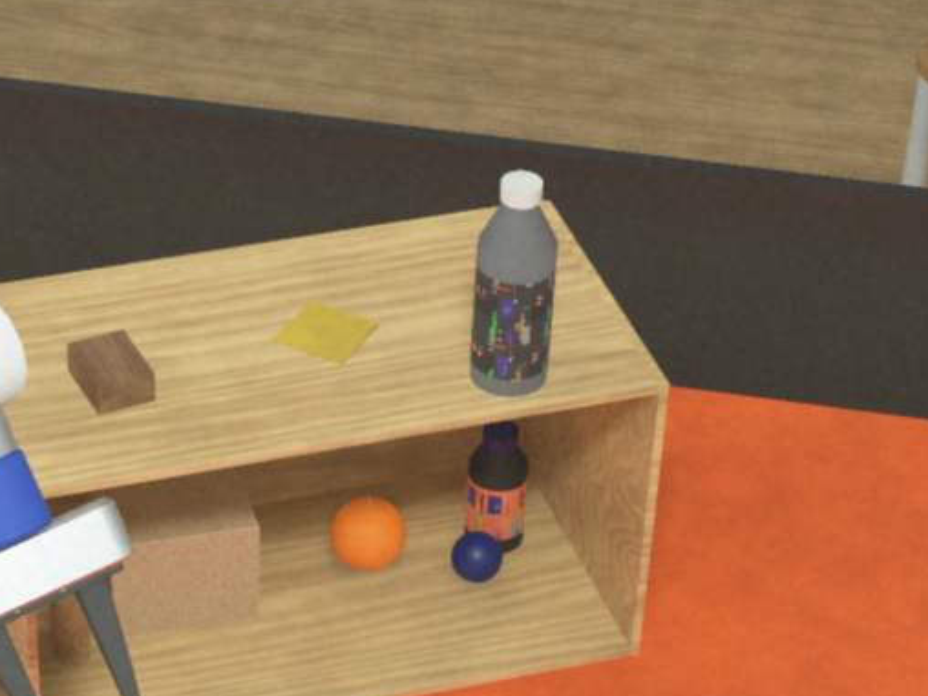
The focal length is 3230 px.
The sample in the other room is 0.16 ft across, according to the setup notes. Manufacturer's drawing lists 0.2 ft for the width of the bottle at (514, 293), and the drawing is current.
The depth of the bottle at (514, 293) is 8.2 ft.
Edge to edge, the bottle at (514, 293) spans 0.2 ft.
